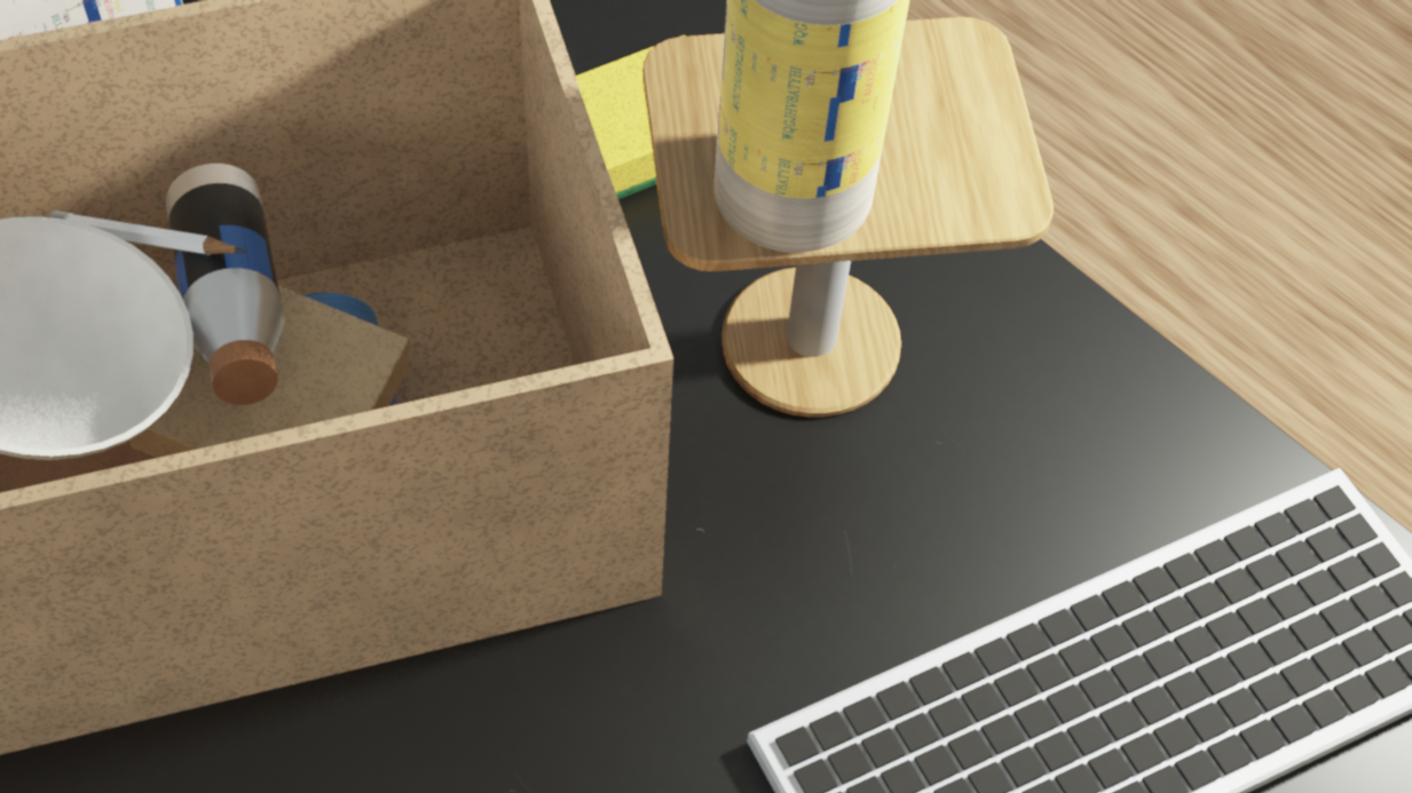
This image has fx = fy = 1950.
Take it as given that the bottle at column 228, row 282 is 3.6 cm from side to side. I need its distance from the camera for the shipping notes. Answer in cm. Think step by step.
True size = 3.6 cm, as given
Edge pixels: (180, 293), (274, 274)
Size in pixels = sqrt((274 - 180)^2 + (293 - 274)^2) = 96 px
Distance = focal length * true size / size in pixels = 1950 * 3.6 / 96 = 73.1 cm
